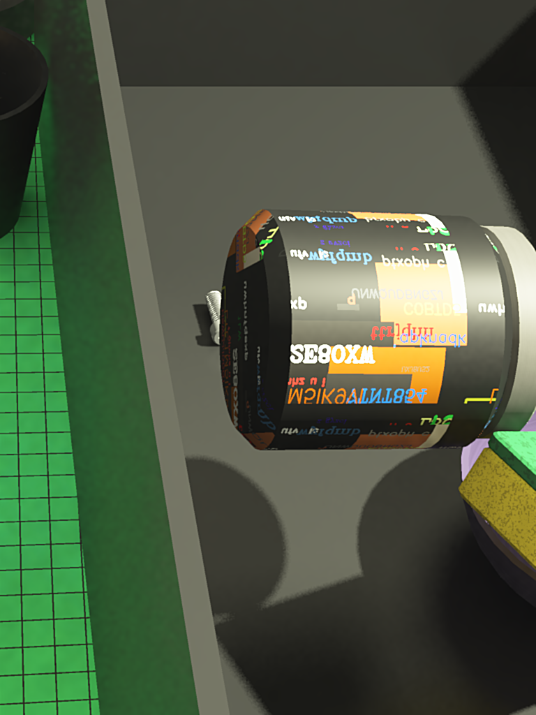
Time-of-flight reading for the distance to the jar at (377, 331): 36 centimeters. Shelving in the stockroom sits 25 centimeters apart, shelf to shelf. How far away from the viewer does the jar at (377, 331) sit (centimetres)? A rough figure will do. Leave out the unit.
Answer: 36
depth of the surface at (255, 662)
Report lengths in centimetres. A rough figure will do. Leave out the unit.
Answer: 43
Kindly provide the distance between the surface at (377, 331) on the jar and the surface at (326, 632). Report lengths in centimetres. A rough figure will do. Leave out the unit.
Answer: 12
